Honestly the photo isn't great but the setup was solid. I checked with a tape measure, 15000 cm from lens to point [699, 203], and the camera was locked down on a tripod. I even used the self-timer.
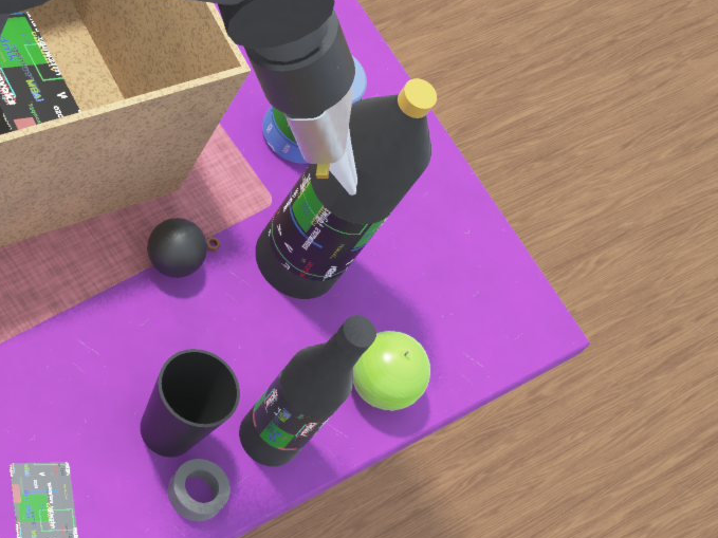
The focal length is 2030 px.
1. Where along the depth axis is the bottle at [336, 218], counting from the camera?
about 185 cm
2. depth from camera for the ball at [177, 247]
about 189 cm
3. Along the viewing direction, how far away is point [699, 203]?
About 320 cm, going by the photo. Is 15000 cm a typo?
